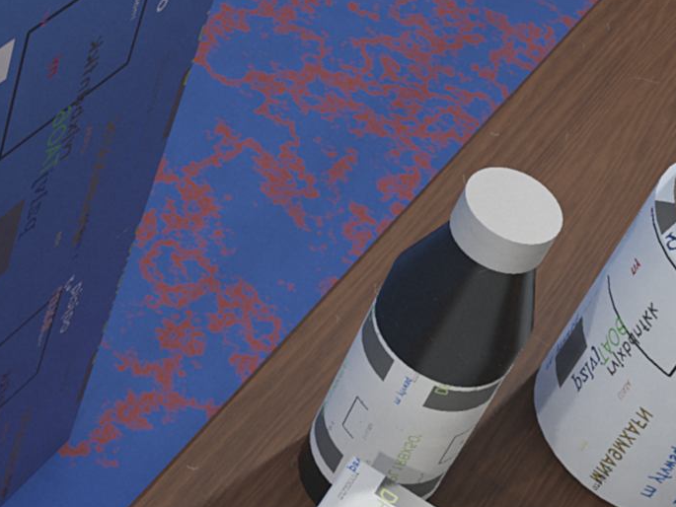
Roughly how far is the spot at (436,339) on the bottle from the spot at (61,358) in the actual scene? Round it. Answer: about 94 cm
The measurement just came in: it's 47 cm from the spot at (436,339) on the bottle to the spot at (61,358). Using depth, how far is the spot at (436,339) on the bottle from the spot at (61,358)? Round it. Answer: 47 cm
